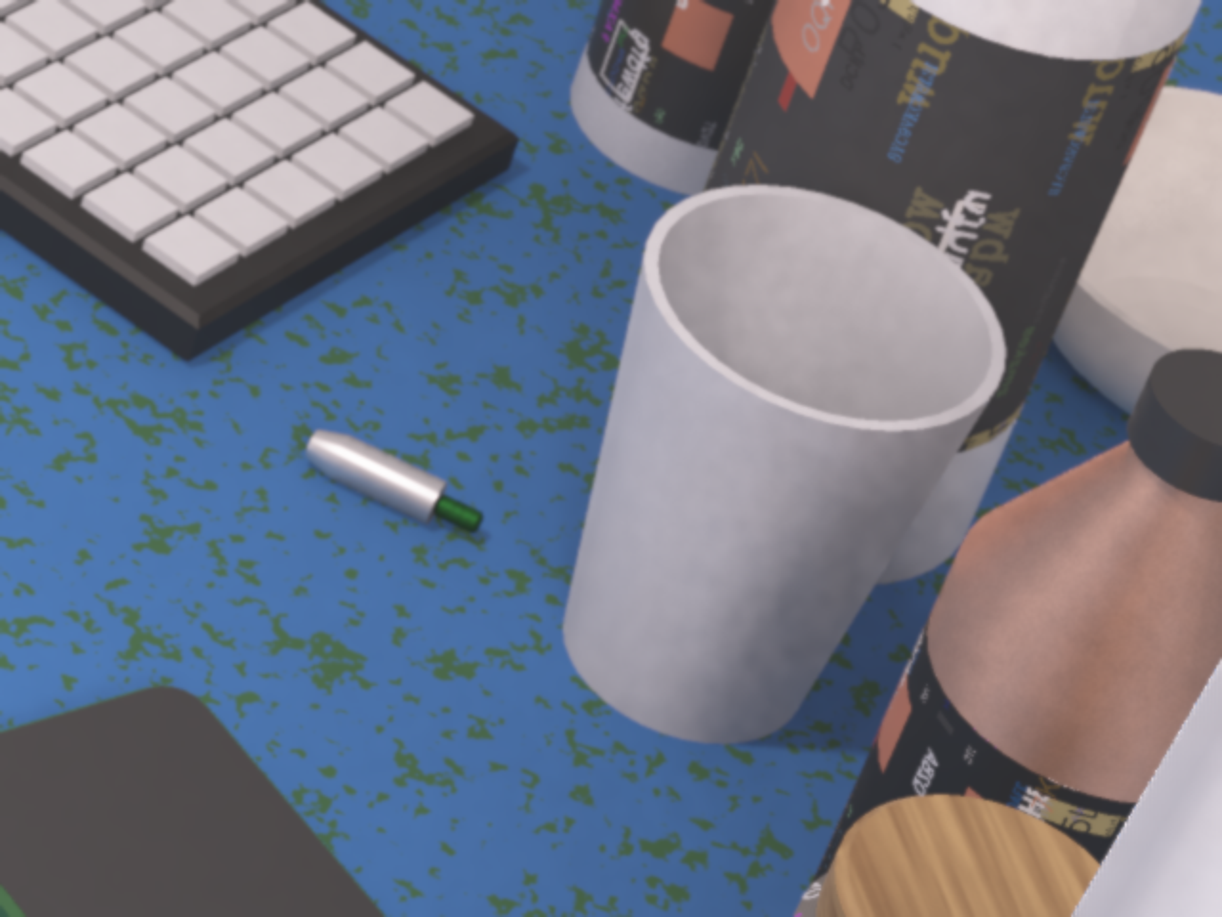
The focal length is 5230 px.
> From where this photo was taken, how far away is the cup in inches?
43.5
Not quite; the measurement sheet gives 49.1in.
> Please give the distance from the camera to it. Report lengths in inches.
49.1
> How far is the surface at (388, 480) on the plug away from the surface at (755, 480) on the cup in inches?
5.1
